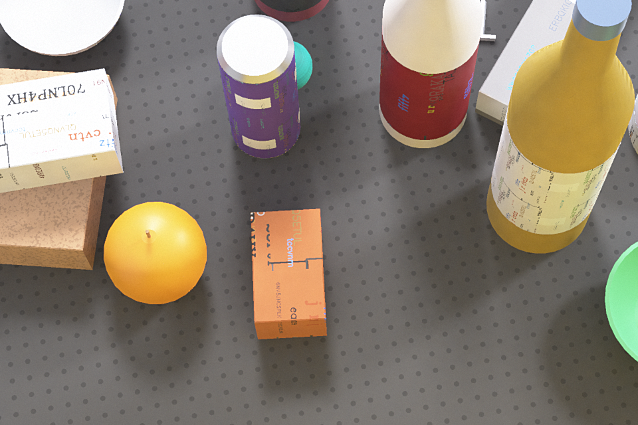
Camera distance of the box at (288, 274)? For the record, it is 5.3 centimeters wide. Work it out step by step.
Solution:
True size ≈ 5.3 cm (given)
Endpoints: (252, 275), (323, 272)
Size in the image = √((323 − 252)² + (275 − 272)²) = 71 px
Focal length ≈ 1410 px
Depth = focal length × true size / size in the image = 1410 × 5.3 / 71 = 105.3 cm
